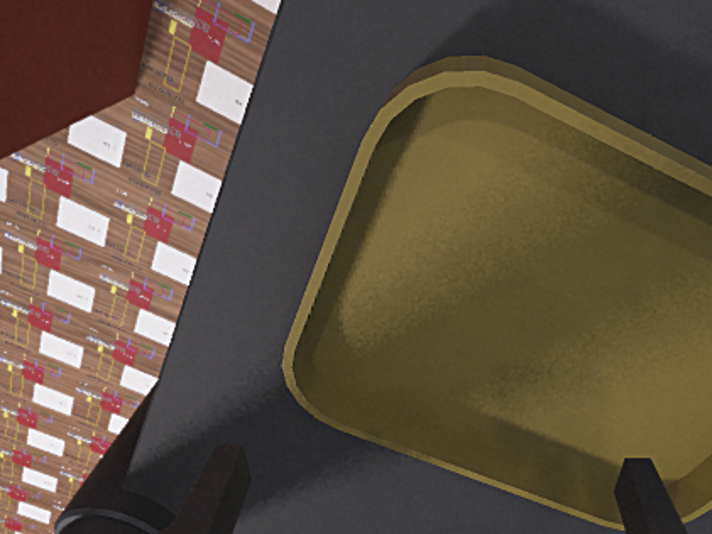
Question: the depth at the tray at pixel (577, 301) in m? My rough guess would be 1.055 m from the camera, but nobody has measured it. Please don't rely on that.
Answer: about 0.256 m

